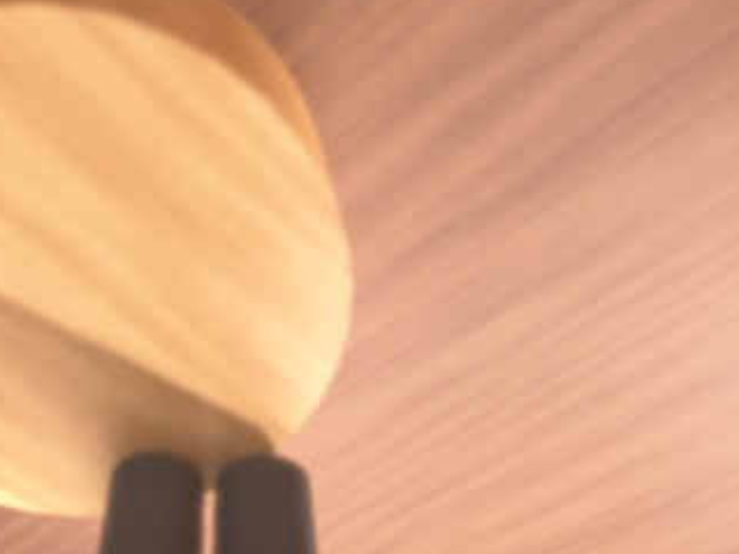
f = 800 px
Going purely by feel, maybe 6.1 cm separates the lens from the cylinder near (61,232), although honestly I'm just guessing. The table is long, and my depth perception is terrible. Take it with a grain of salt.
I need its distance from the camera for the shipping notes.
approx. 7 cm

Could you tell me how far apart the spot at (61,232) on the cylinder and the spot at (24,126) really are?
approx. 1 cm

